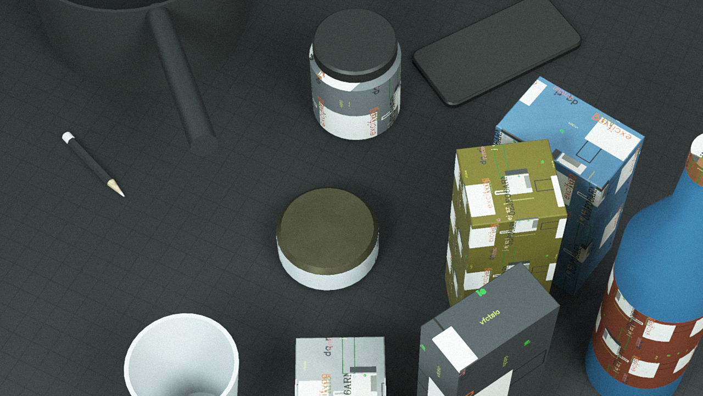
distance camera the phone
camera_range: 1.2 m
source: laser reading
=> 1.2 m
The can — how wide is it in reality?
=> 0.084 m
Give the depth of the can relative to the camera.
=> 1.064 m
